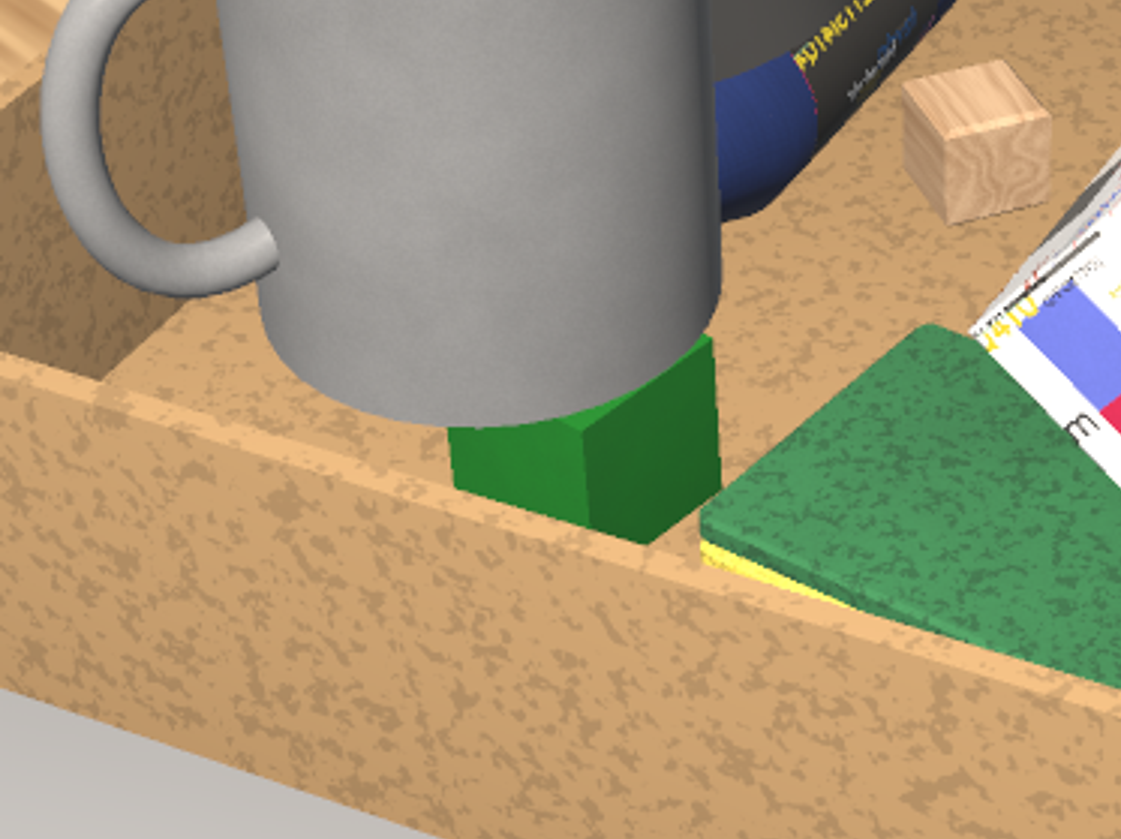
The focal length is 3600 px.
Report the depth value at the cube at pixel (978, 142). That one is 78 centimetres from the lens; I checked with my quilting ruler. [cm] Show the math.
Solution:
Distance = 78.0 cm (as stated)
No estimate is needed, so the answer is 78.0 cm.
